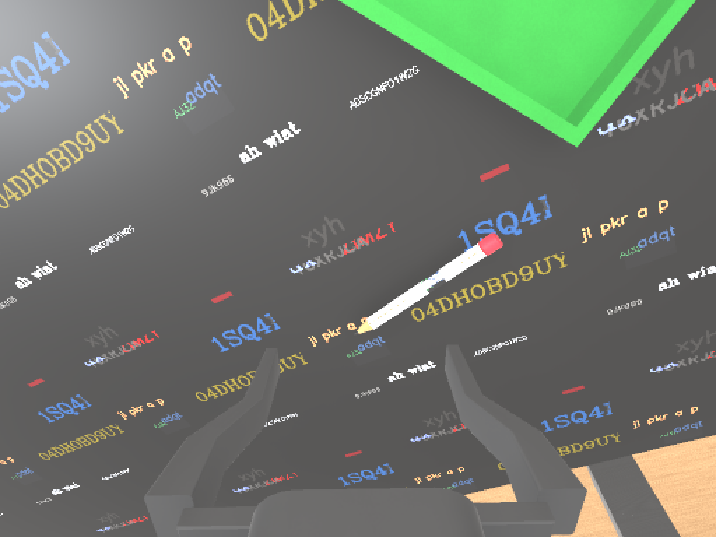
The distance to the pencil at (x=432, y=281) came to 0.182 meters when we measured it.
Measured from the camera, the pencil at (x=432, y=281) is 0.182 meters away.
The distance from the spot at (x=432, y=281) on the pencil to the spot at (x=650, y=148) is 0.099 meters.
